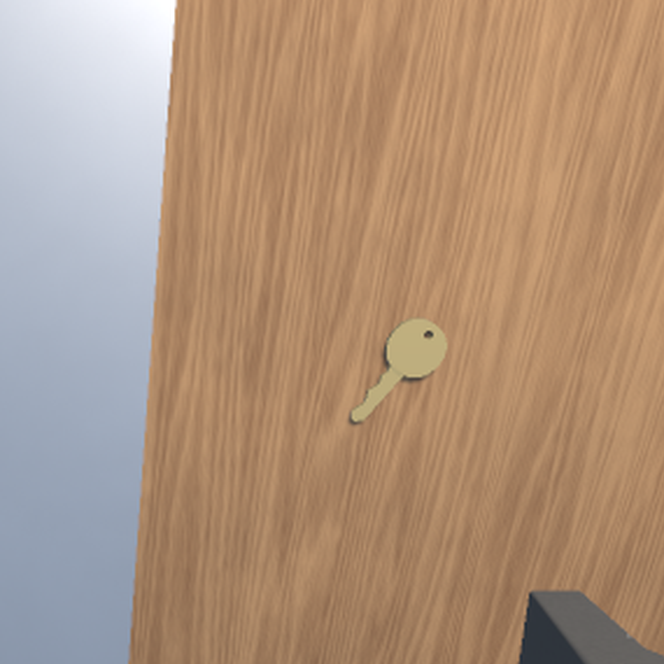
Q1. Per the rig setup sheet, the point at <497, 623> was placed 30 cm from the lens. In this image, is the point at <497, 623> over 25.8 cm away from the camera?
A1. Yep.

